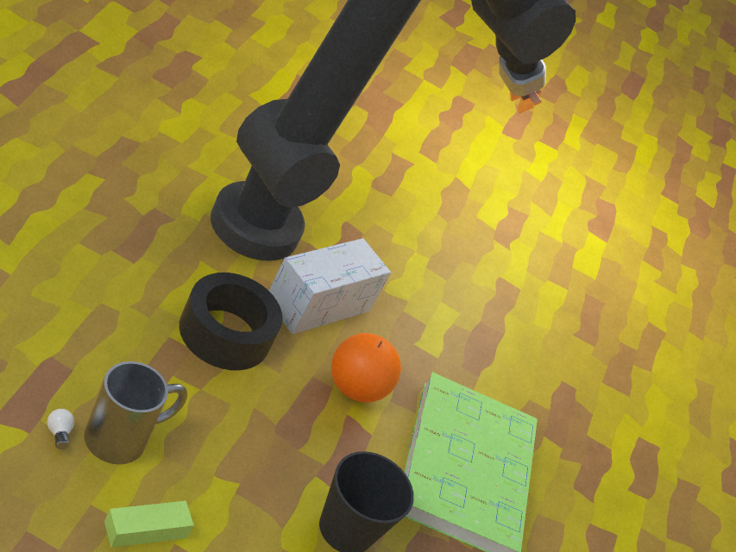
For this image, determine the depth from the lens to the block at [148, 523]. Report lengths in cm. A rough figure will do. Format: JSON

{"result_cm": 124}

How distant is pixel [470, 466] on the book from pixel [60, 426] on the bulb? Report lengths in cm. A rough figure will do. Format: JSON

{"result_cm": 48}

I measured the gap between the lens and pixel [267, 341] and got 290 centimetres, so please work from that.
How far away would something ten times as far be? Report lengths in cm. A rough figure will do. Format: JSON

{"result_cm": 2900}

